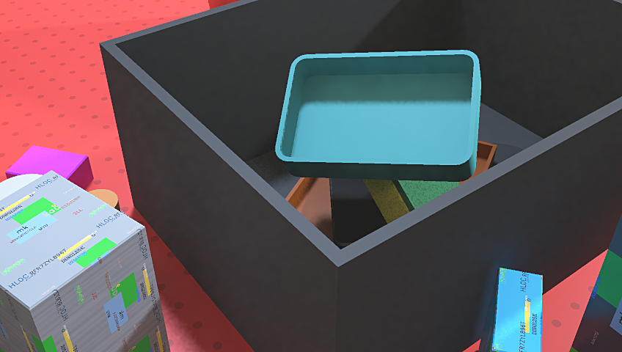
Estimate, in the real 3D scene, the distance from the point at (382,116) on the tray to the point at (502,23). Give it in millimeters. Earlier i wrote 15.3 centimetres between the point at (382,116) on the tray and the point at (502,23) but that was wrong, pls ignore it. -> 249
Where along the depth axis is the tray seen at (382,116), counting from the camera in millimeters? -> 541
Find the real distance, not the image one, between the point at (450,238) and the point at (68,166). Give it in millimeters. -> 390
